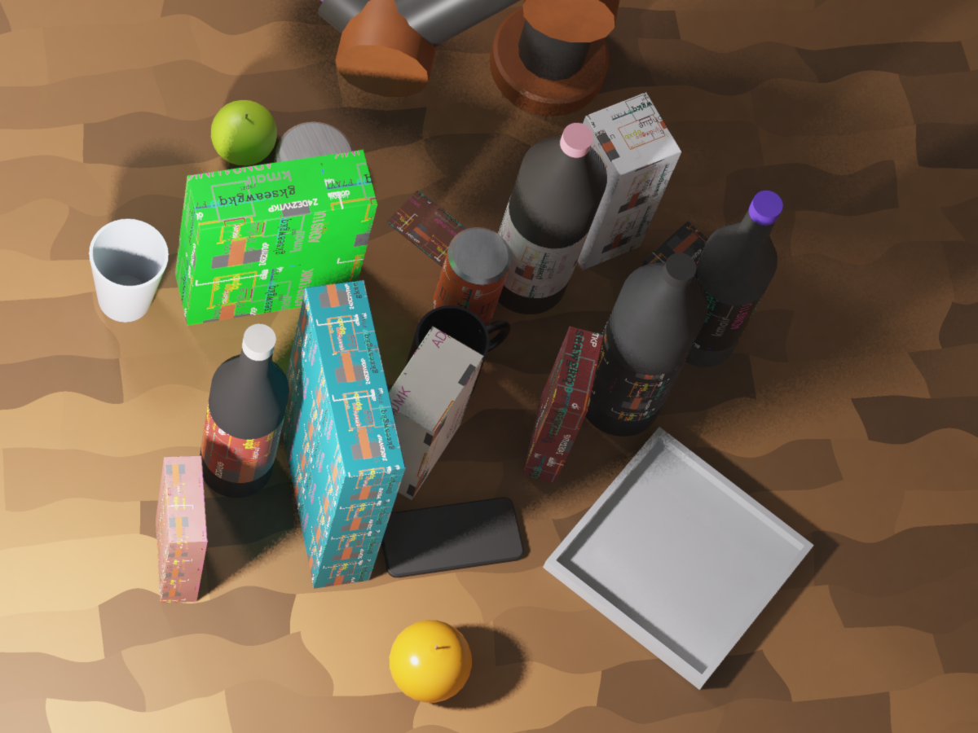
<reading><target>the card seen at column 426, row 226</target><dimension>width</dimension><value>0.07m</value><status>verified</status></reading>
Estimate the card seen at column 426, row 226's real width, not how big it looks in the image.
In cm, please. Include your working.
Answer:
Actual size = 7.0 cm (your figure)
So the width is 7.0 cm.
